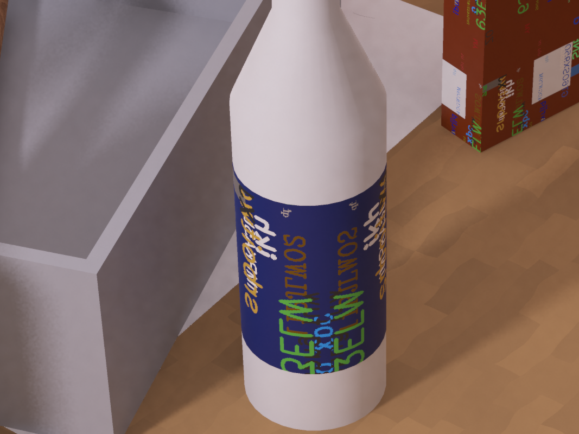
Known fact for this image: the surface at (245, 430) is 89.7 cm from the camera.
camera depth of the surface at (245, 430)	89.7 cm
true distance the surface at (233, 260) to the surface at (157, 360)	7.9 cm
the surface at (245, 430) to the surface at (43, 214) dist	17.2 cm
